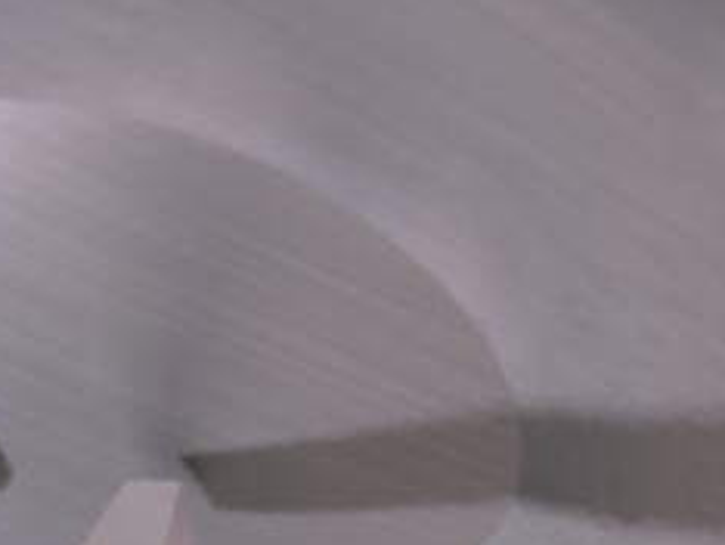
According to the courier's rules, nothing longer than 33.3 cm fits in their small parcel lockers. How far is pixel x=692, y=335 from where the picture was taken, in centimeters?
6.6 cm
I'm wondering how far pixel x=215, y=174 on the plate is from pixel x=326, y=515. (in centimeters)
5.1 cm
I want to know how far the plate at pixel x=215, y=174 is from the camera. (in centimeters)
6.7 cm
